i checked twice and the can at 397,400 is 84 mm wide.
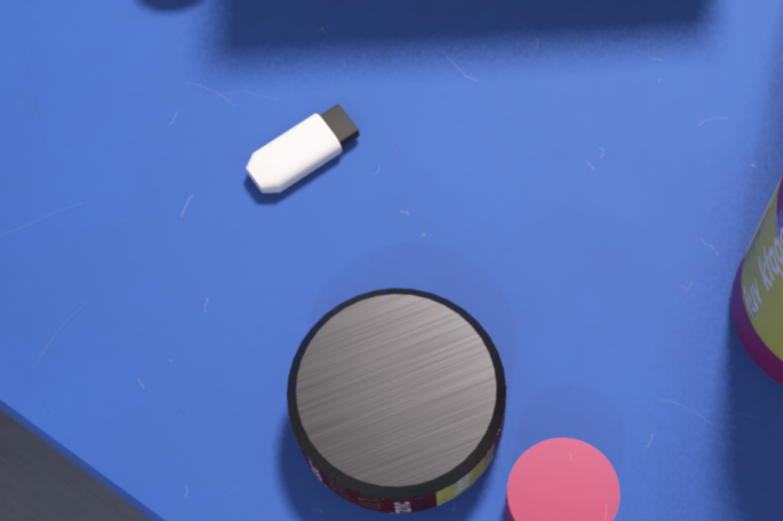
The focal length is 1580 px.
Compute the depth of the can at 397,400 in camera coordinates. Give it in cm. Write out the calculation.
True size = 8.4 cm (your figure)
Edges: (287, 400), (505, 400)
Apparent size = 505 - 287 = 218 px
Distance from the camera = focal length × true size / apparent size = 1580 × 8.4 / 218 = 60.9 cm
